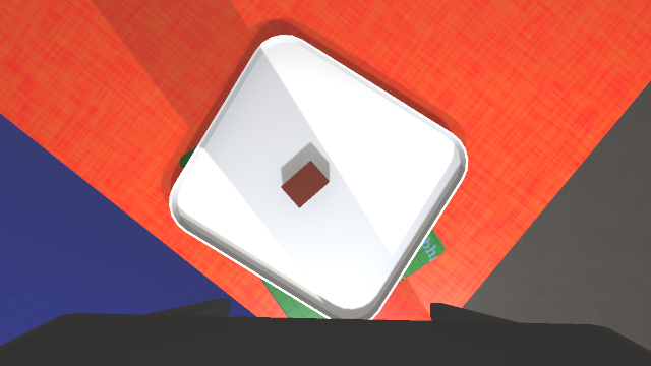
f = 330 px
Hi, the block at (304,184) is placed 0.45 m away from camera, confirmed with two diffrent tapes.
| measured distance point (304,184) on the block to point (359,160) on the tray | 0.09 m |
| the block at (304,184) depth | 0.45 m |
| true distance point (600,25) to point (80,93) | 0.74 m |
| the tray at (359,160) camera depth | 0.47 m |
